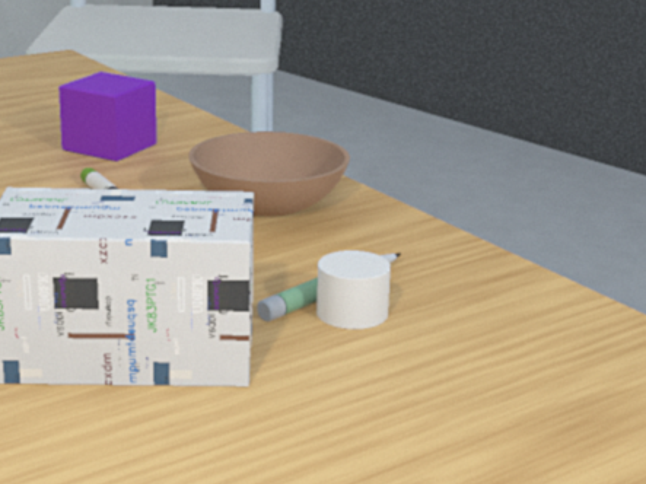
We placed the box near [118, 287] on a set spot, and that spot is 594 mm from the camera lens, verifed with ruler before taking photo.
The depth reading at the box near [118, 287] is 594 mm.
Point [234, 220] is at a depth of 611 mm.
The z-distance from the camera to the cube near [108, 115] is 908 mm.
